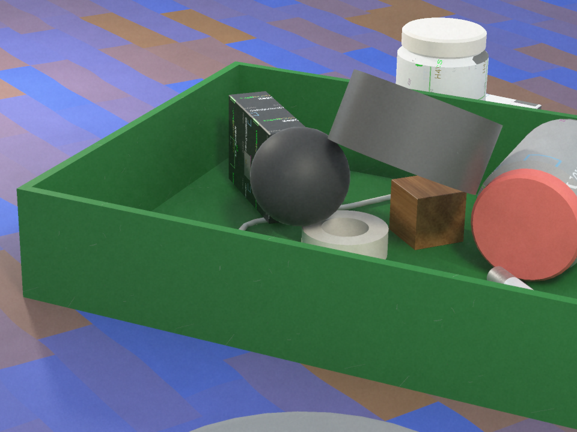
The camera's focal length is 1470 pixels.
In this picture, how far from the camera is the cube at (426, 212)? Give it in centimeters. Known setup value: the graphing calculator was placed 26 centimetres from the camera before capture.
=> 100.2 centimeters
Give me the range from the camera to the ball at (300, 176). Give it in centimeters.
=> 94.8 centimeters
